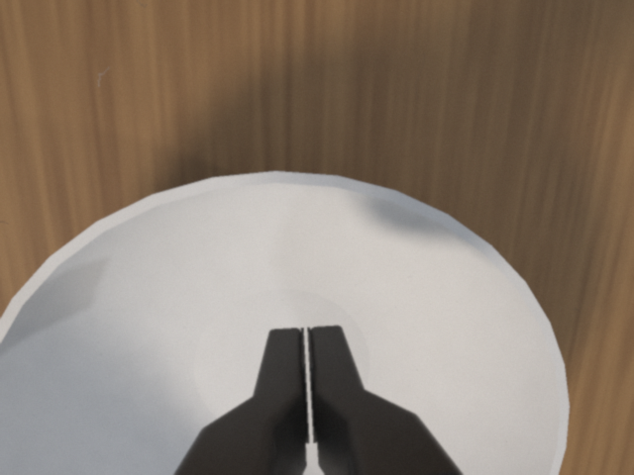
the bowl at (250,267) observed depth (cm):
18
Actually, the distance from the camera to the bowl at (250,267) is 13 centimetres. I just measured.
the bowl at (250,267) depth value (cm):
13
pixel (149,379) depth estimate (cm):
14
